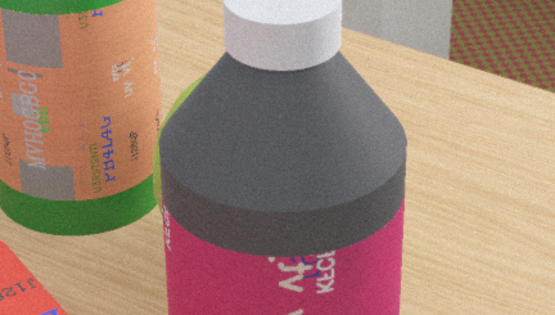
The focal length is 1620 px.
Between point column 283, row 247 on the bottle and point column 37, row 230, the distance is 178 millimetres.
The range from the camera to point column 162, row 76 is 656 millimetres.
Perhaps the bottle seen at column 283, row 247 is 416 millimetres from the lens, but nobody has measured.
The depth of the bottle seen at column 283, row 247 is 411 millimetres.
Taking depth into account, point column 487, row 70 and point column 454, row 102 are 1779 millimetres apart.
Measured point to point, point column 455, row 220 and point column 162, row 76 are 149 millimetres apart.
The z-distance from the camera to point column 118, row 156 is 553 millimetres.
